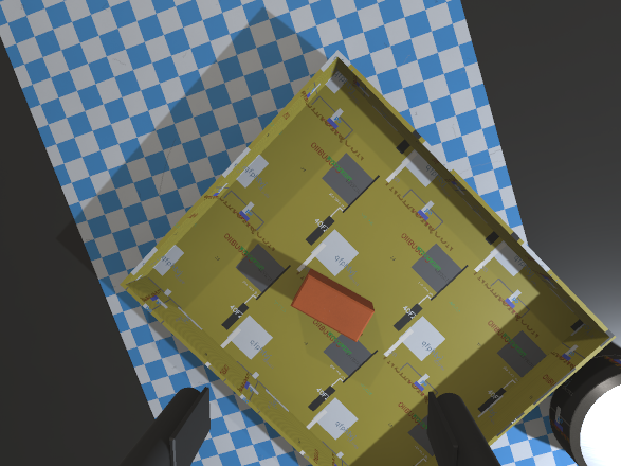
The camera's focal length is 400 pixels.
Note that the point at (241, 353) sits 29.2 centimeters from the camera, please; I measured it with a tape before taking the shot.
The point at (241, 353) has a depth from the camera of 29.2 centimeters.
